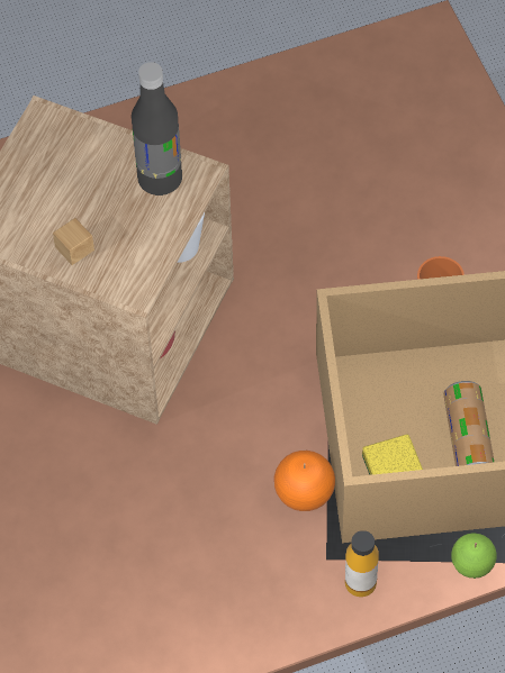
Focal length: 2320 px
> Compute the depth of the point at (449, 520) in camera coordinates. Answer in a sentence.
The camera depth at the point at (449, 520) is 310 cm.
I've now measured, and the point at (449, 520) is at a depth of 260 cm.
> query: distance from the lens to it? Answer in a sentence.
In camera coordinates, the point at (449, 520) has a depth of 260 cm.
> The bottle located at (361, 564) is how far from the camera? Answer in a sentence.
The bottle located at (361, 564) has a depth from the camera of 252 cm.
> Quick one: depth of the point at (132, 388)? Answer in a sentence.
The depth of the point at (132, 388) is 265 cm.
